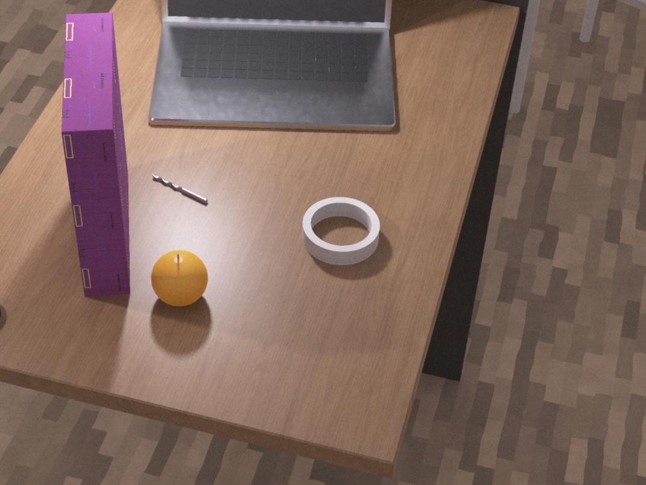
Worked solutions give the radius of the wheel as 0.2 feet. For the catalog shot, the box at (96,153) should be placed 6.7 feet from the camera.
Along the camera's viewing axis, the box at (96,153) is 4.5 feet out.
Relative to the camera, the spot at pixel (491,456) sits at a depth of 8.2 feet.
